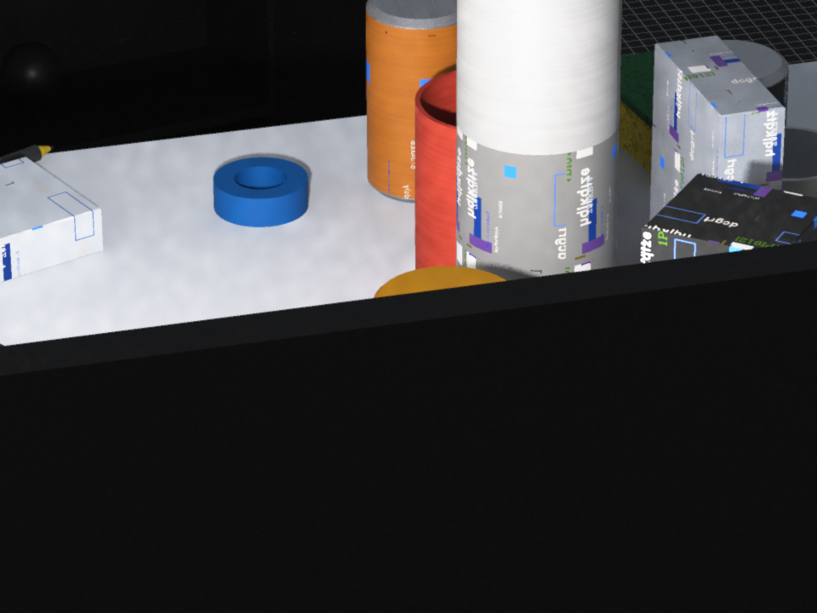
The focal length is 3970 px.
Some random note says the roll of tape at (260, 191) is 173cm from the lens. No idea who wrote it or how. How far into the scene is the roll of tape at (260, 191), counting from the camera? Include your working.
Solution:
Actual span ≈ 5.6 cm
Edges: (214, 192), (307, 192)
Apparent span = 307 − 214 = 93 px
Depth = focal length × actual span ÷ apparent span = 3970 × 5.6 ÷ 93 = 239.1 cm
